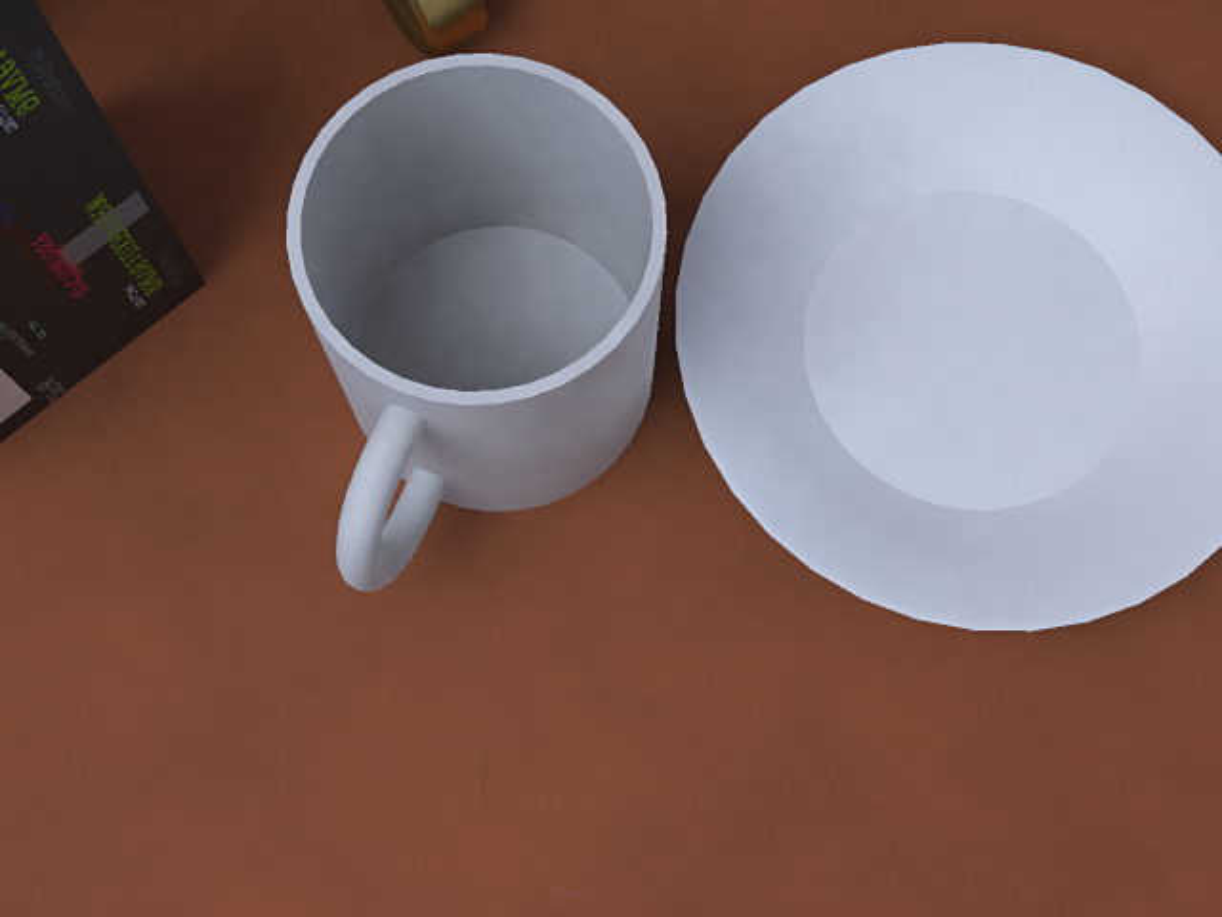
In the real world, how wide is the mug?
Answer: 75 millimeters
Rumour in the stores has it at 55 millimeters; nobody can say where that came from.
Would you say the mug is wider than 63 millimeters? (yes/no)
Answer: Yes
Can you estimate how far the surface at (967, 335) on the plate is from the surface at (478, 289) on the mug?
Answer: 134 millimeters
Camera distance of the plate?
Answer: 456 millimeters
